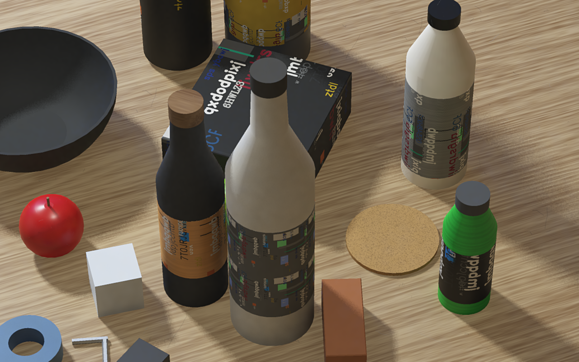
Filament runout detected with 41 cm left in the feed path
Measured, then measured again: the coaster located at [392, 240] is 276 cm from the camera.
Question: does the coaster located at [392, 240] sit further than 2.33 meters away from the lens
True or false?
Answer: true

